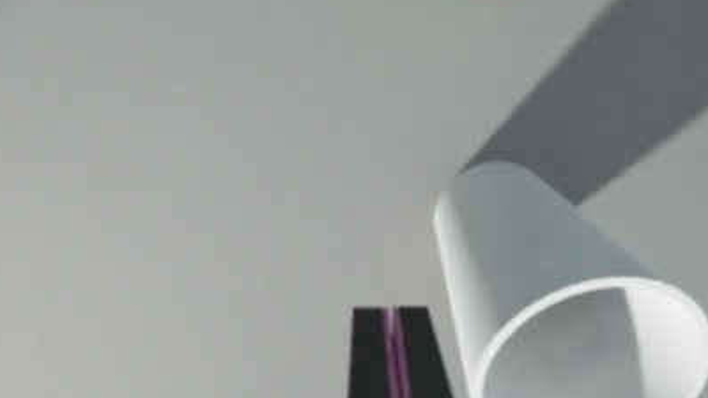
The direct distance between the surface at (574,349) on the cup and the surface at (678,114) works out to 11.3 centimetres.
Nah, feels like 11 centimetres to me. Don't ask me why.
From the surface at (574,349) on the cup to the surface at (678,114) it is 11.3 centimetres.
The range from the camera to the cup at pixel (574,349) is 22.6 centimetres.
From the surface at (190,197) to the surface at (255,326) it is 7.4 centimetres.
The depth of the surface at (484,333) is 17.5 centimetres.
